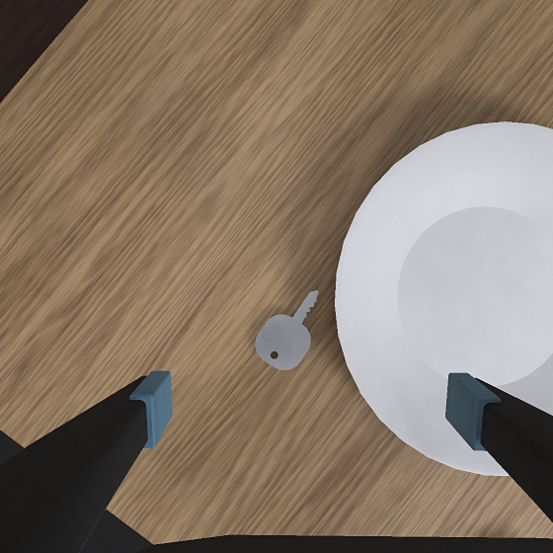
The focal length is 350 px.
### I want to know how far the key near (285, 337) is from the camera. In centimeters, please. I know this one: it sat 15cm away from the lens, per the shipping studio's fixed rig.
15 cm

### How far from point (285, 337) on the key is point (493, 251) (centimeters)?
9.8 cm

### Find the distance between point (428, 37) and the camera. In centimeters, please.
15.7 cm

